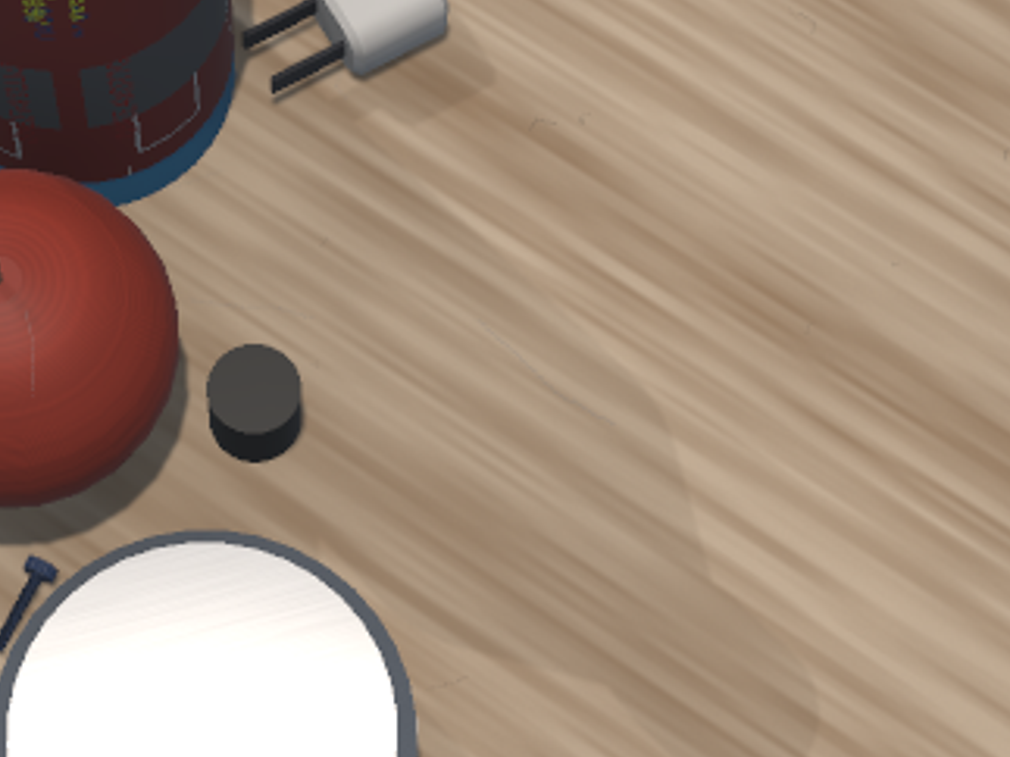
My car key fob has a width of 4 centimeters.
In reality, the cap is 2 centimeters wide.
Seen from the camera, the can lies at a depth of 64 centimeters.
